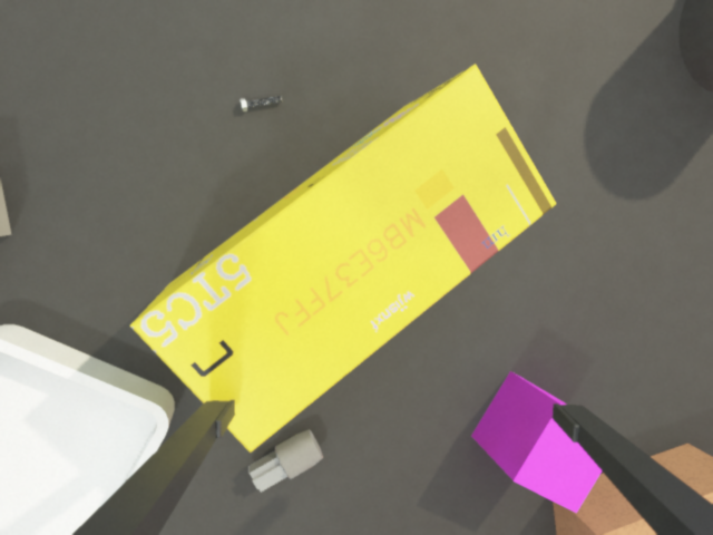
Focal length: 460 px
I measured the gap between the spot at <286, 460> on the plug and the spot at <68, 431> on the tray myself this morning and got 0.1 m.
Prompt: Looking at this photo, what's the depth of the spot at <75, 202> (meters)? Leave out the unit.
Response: 0.198

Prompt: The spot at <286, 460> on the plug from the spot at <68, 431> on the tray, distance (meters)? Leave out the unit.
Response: 0.1

